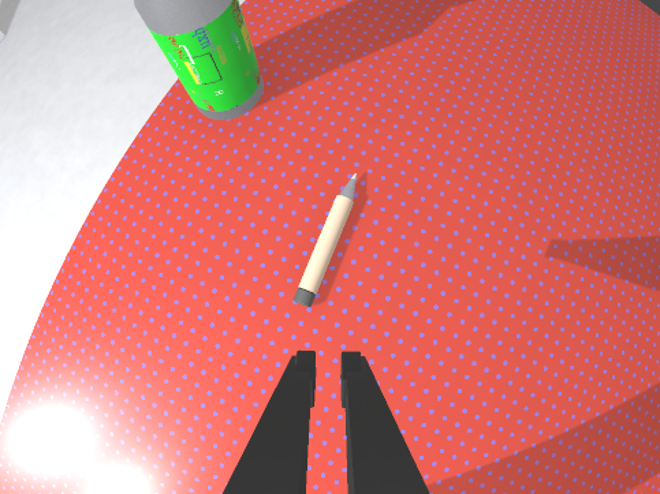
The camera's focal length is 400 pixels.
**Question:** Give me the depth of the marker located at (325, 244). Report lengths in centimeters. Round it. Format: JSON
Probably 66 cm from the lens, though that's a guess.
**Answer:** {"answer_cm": 28}

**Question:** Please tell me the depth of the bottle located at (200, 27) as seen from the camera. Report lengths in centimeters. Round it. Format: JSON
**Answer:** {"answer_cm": 21}

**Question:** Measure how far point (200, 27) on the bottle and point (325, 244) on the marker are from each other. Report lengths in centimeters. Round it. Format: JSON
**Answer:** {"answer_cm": 17}

